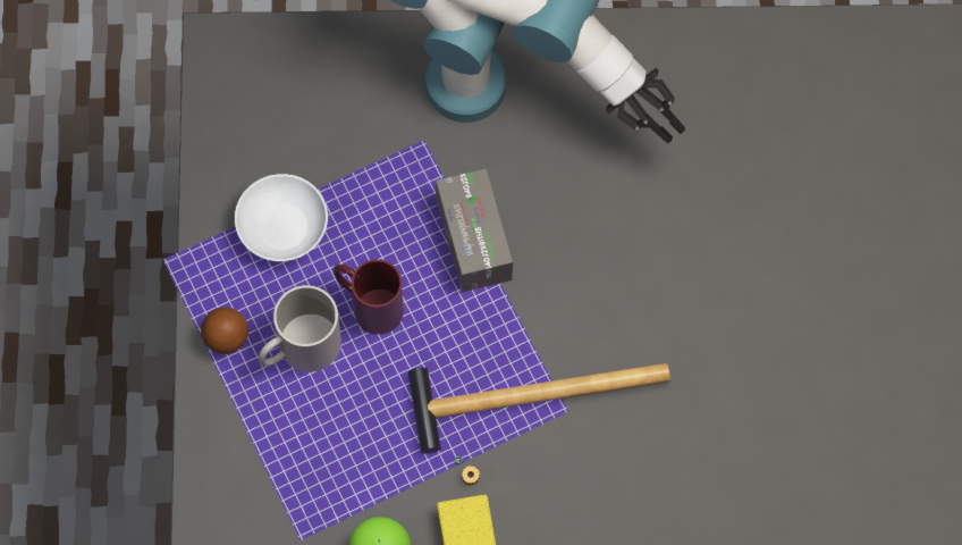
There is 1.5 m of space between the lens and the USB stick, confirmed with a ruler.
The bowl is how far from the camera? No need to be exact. 3.5 m
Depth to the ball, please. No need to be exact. 3.4 m
